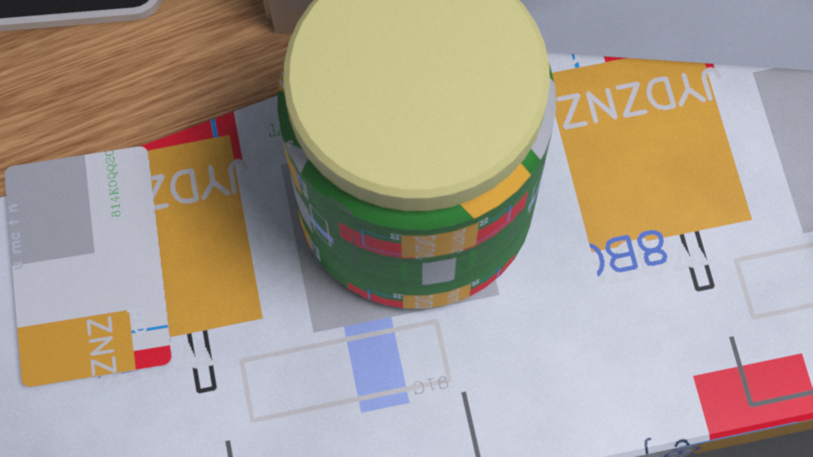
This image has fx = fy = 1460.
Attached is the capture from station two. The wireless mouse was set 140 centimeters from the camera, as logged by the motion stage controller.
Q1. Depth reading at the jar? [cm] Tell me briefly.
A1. Roughly 43.1 centimeters.

